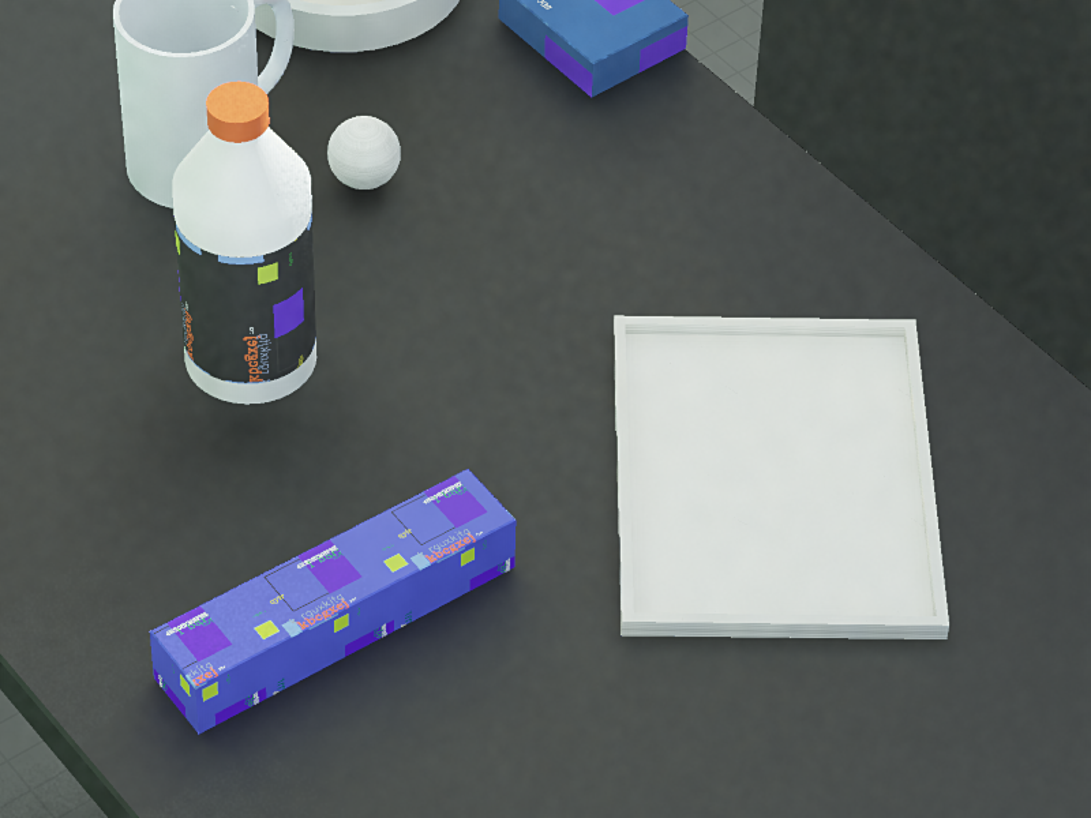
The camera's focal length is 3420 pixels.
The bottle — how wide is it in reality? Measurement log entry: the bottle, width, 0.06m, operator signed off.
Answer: 0.06m.
